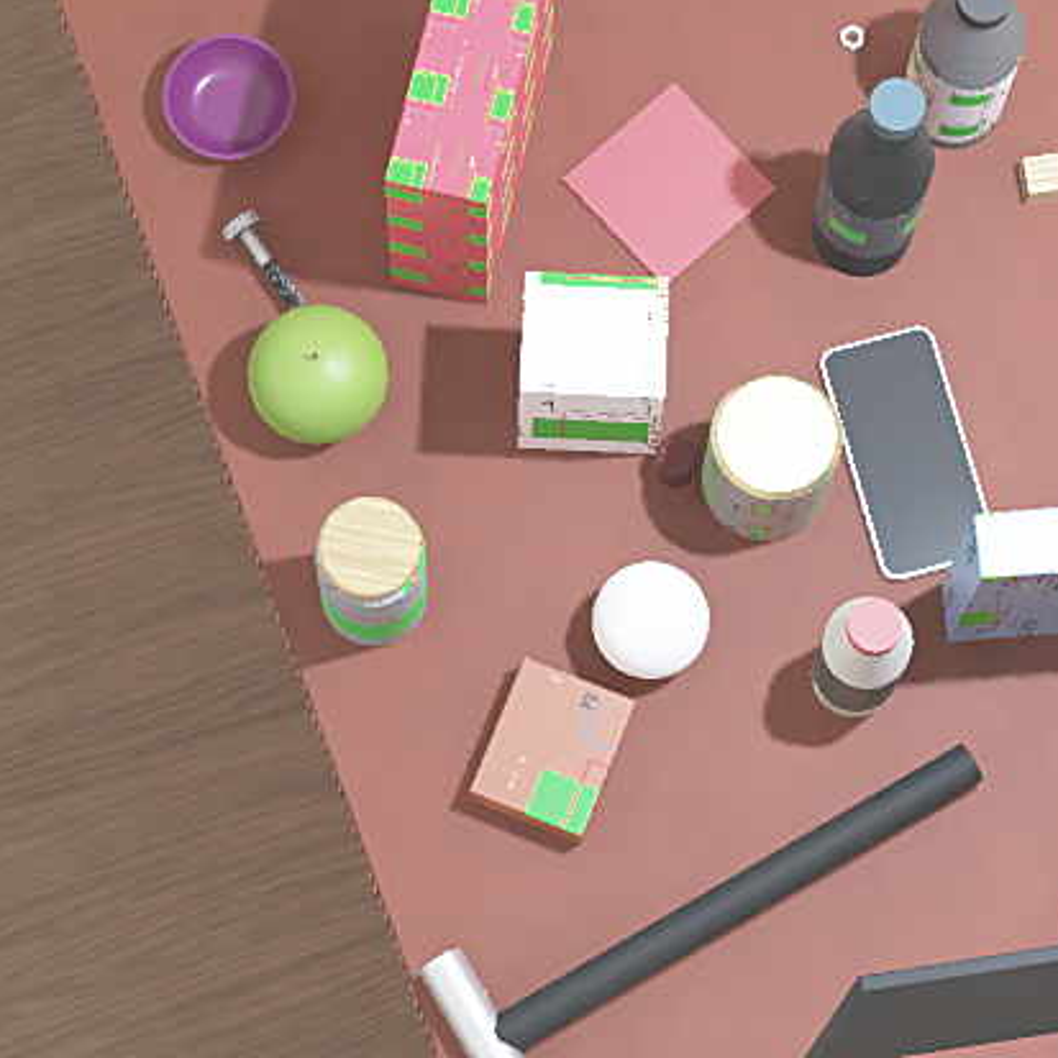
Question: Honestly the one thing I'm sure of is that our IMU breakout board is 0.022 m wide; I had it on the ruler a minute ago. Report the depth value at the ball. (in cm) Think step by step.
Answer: True size ≈ 6.5 cm
Opposite edges: (594, 606), (706, 634)
Size in the image = √((706 - 594)² + (634 - 606)²) = 115 px
Focal length ≈ 4370 px
Depth = focal length × true size / size in the image = 4370 × 6.5 / 115 = 247.0 cm
